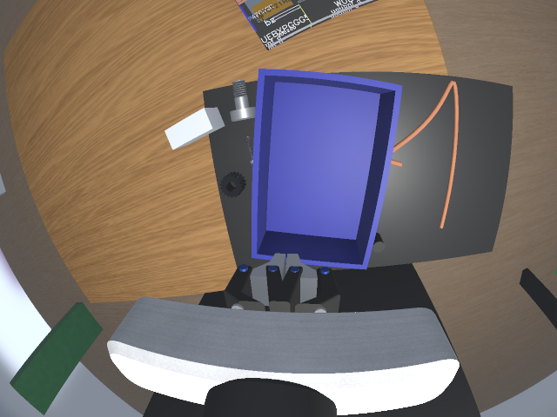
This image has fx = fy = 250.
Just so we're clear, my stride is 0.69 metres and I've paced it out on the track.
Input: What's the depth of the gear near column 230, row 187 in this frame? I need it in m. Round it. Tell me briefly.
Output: 0.32 metres, roughly.
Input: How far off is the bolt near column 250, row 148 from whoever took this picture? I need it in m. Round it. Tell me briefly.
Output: About 0.3 metres.
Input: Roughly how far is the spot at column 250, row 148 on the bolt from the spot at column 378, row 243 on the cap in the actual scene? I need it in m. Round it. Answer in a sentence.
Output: My estimate is 0.2 metres.
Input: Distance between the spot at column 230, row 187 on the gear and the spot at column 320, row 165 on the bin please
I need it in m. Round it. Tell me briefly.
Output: About 0.12 metres, straight-line.
